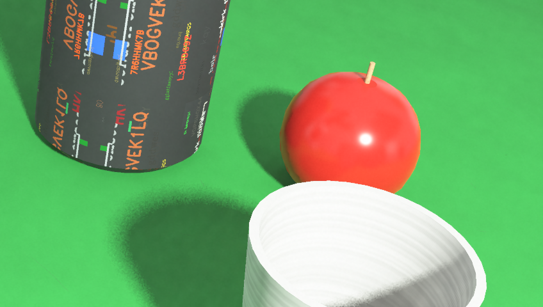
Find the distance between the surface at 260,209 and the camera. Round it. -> approximately 11 inches
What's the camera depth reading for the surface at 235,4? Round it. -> approximately 25 inches
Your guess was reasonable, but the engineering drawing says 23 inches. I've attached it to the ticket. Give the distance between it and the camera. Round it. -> 23 inches
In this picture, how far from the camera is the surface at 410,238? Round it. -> approximately 11 inches
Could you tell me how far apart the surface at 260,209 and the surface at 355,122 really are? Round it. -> approximately 5 inches
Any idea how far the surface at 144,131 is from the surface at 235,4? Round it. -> approximately 9 inches
